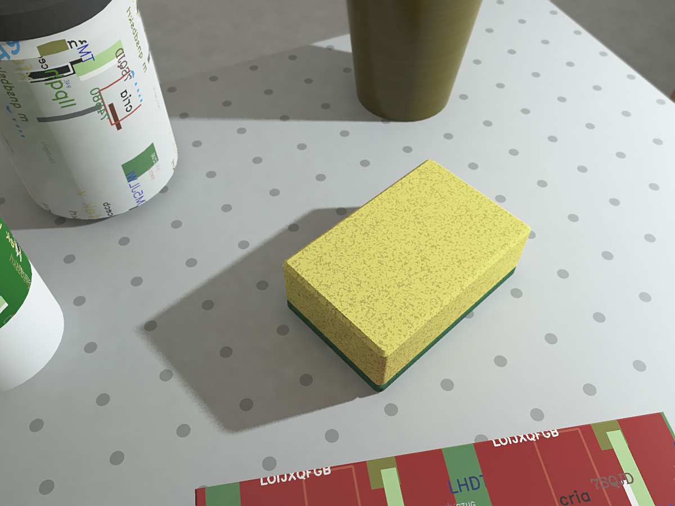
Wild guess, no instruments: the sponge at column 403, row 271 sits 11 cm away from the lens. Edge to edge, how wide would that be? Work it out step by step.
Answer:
Depth ≈ 29.3 cm
Edge pixels: (357, 210), (458, 322)
Span in the image = √((458 - 357)² + (322 - 210)²) = 151 px
Focal length ≈ 610 px
Real span = depth × span in the image / focal length = 29.3 × 151 / 610 = 7.3 cm
